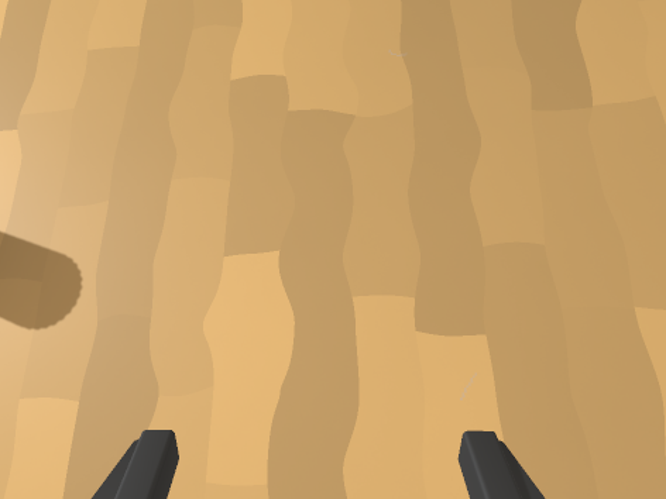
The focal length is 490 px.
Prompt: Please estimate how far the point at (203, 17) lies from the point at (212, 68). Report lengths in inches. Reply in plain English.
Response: approx 1.1 inches

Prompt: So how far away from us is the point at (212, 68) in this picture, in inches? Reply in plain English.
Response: It's 7.9 inches away.

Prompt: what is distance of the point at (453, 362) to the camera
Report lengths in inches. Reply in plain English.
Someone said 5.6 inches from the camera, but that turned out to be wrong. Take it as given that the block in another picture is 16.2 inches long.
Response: Approximately 6 inches.

